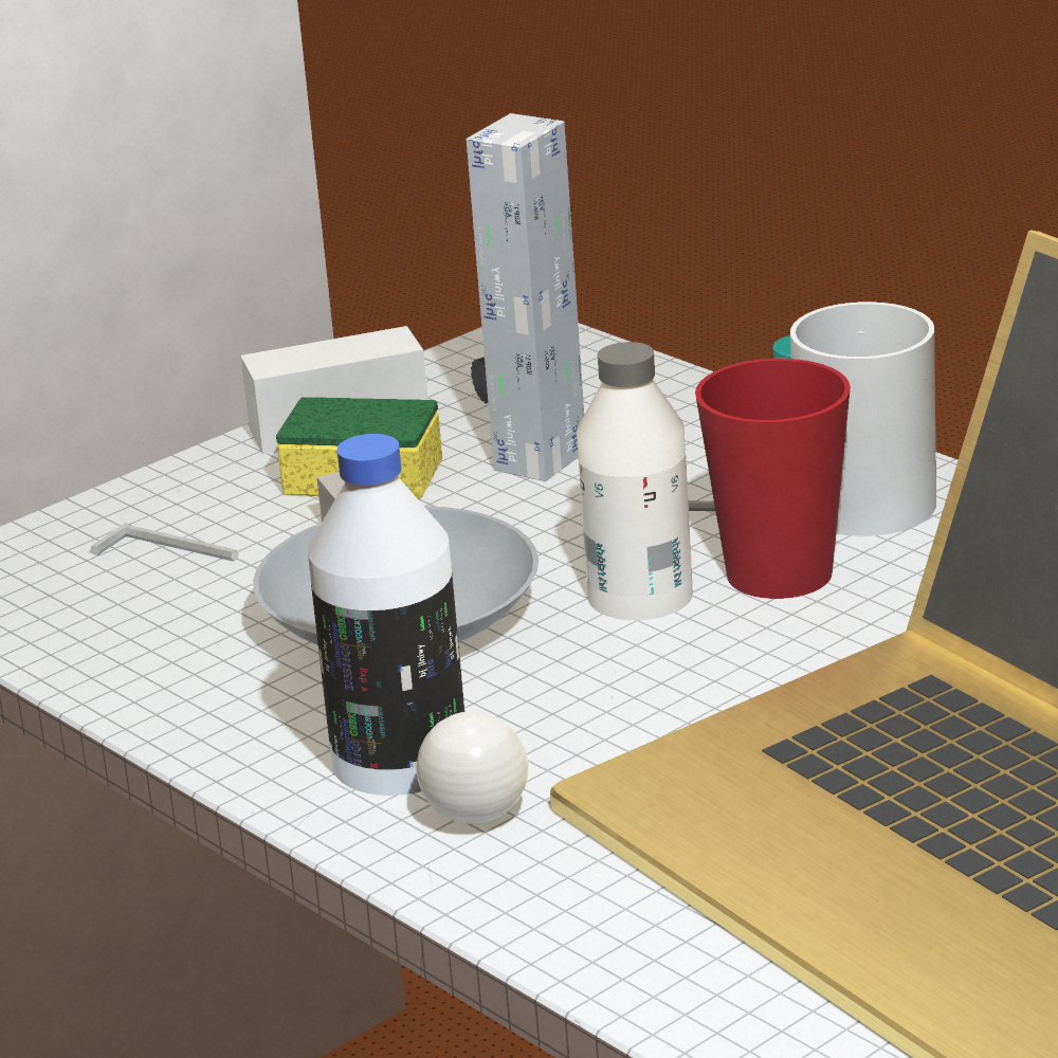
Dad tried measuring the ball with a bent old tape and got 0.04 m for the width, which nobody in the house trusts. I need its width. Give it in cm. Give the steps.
Depth ≈ 148.0 cm
Opposite edges: (432, 807), (512, 727)
Size in the image = √((512 − 432)² + (807 − 727)²) = 113 px
Focal length ≈ 3080 px
Physical size = depth × size in the image / focal length = 148.0 × 113 / 3080 = 5.4 cm
